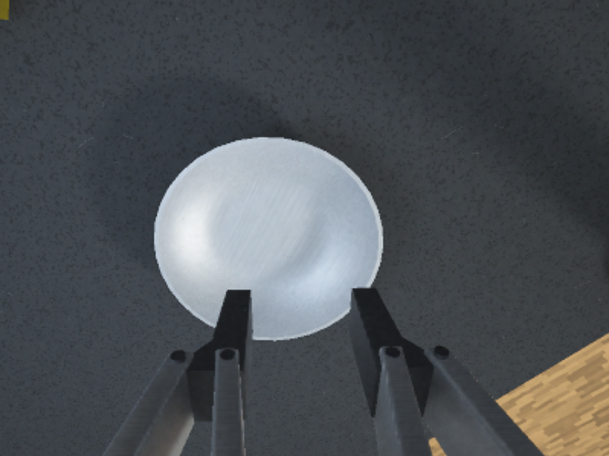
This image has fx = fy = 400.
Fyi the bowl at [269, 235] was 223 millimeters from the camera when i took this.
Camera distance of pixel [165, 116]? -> 195 millimeters
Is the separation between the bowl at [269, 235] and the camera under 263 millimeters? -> Yes
